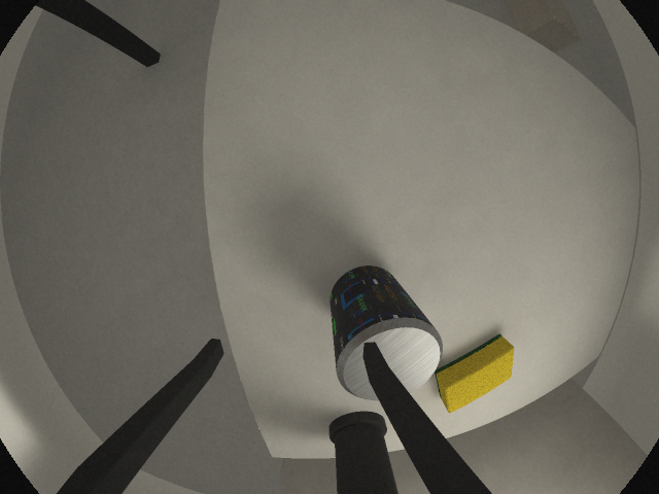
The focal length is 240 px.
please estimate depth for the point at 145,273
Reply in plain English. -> The point at 145,273 sits 110.8cm from the camera.
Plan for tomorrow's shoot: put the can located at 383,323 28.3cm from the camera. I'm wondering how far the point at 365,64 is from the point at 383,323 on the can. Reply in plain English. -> As the crow flies, the point at 383,323 on the can to the point at 365,64 is 23.4cm.
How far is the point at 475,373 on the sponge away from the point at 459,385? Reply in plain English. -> Straight-line distance, the point at 475,373 on the sponge to the point at 459,385: 2.6cm.
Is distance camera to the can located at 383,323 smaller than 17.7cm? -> yep
